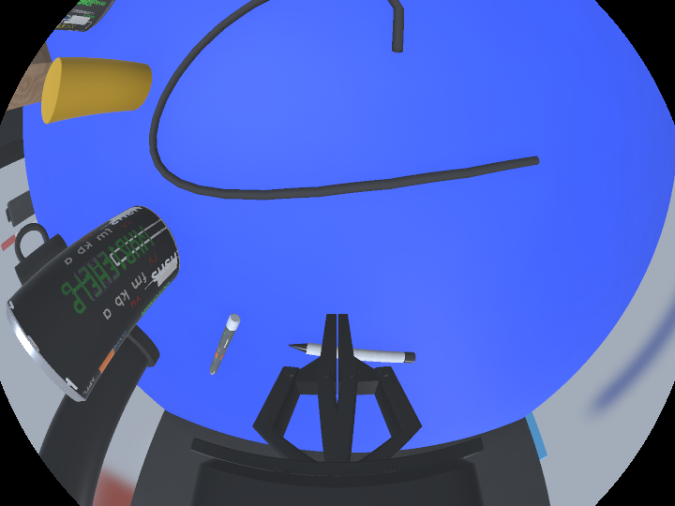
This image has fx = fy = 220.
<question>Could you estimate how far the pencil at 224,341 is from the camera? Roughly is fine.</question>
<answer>17 cm</answer>
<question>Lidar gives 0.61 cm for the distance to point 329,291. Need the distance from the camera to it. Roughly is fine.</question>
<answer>0.61 cm can't be right. It looks like about 14 cm.</answer>
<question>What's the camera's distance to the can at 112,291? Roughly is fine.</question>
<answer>7 cm</answer>
